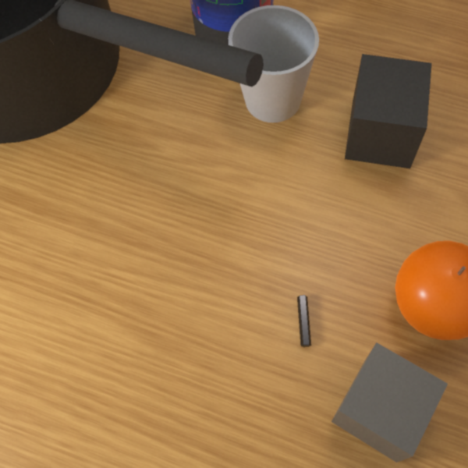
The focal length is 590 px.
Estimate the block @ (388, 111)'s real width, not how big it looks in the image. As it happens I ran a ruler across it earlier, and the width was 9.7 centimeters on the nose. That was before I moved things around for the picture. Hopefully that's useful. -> 9.7 centimeters
